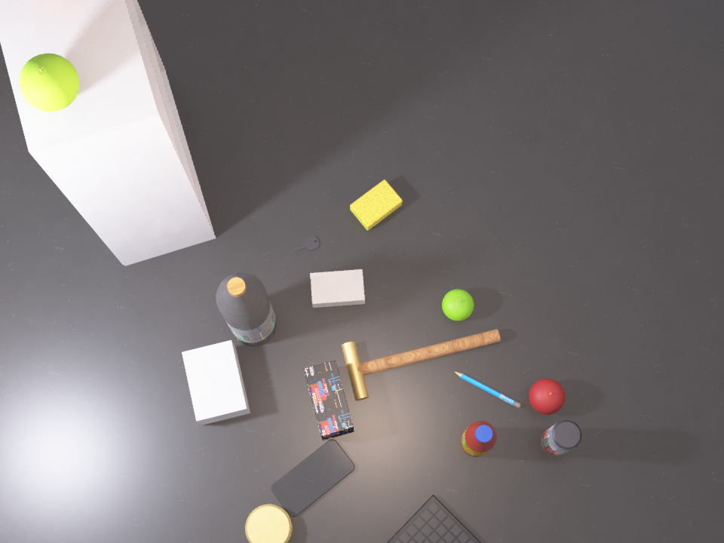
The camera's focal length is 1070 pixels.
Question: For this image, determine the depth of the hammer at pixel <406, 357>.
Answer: 6.7 ft

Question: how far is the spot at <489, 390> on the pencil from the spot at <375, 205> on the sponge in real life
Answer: 1.4 ft

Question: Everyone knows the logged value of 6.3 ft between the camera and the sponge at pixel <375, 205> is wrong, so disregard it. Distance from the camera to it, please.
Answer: 6.9 ft

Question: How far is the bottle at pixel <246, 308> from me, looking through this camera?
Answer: 6 ft

